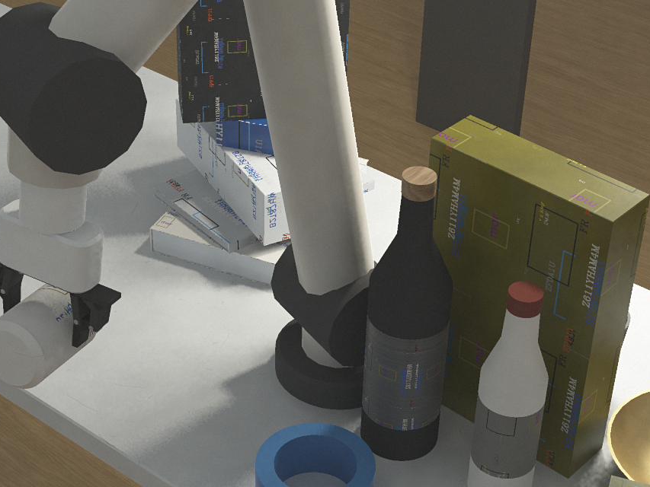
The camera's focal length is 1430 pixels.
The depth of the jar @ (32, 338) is 117.8cm.
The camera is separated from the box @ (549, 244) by 124.8cm.
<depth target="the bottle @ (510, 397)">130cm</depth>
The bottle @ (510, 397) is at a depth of 130cm.
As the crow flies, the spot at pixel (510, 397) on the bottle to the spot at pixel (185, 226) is 54.5cm.
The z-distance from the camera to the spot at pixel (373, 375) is 138.9cm.
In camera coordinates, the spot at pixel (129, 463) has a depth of 142.9cm.
